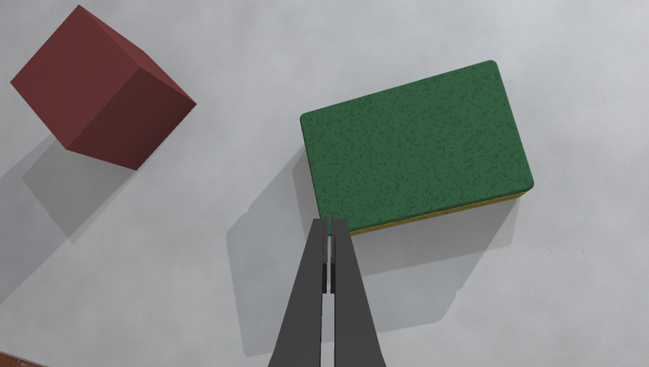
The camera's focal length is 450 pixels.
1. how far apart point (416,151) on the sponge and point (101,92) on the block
~0.166 metres
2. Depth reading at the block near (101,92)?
~0.234 metres
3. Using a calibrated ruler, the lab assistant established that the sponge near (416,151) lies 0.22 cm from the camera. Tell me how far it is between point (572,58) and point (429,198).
~0.114 metres
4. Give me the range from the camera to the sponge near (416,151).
0.22 cm can't be right. It looks like about 0.219 metres.
